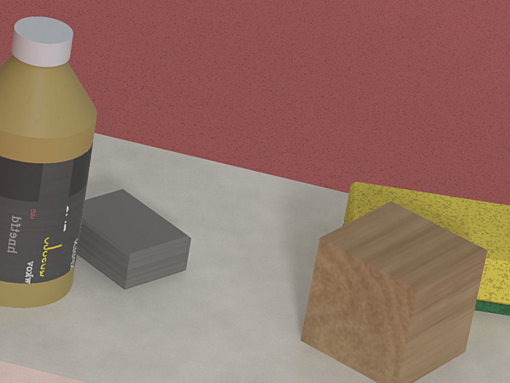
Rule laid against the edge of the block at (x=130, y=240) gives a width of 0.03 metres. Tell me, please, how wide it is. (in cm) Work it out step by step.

Physical size = 3.0 cm (as stated)
No estimate is needed, so the answer is 3.0 cm.
